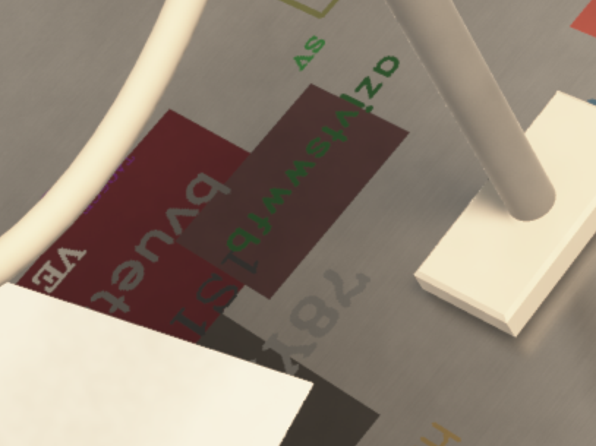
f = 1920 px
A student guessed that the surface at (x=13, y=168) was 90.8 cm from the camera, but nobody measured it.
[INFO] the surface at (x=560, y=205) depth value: 77.6 cm
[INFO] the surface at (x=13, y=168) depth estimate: 94.7 cm
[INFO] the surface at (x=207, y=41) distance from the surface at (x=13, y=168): 11.4 cm
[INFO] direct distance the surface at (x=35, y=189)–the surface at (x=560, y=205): 28 cm
